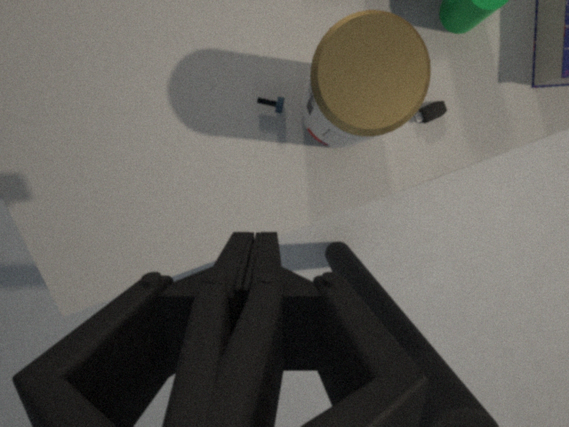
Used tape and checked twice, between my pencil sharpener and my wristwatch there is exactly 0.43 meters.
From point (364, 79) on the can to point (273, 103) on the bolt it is 0.12 meters.
